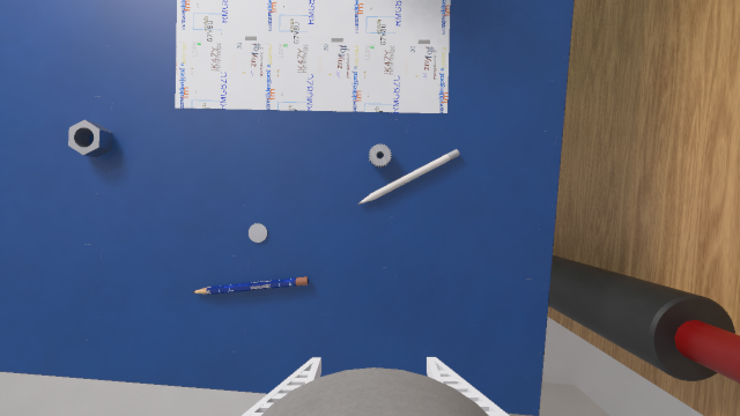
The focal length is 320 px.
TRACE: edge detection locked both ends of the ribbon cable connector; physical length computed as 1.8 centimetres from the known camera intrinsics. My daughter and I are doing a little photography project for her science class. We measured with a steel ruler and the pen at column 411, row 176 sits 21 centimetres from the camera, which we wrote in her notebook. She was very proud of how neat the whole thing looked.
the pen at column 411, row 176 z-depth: 21 centimetres
